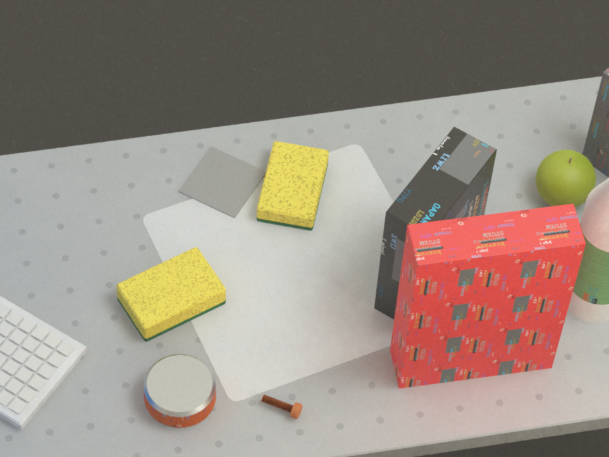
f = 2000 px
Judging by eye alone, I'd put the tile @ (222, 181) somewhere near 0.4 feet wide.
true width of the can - 0.3 feet
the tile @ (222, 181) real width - 0.3 feet
